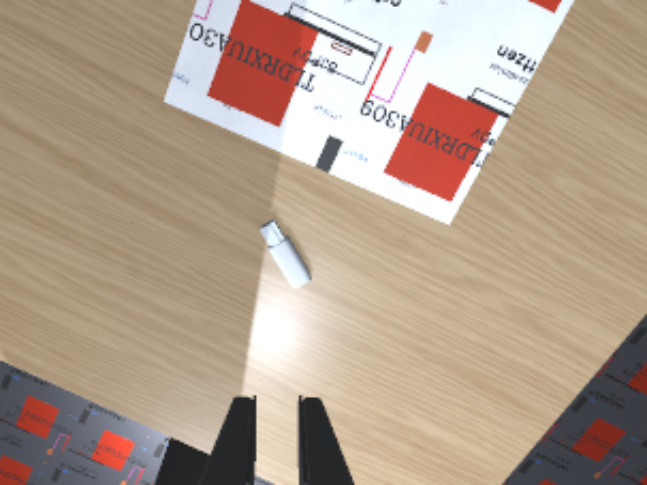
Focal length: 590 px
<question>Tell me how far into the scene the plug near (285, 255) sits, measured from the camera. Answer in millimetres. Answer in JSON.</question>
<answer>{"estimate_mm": 407}</answer>
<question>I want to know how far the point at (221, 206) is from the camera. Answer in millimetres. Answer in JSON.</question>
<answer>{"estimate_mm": 406}</answer>
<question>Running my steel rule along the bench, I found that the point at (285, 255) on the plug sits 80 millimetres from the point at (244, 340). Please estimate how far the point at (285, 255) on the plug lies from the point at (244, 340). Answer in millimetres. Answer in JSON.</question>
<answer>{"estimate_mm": 80}</answer>
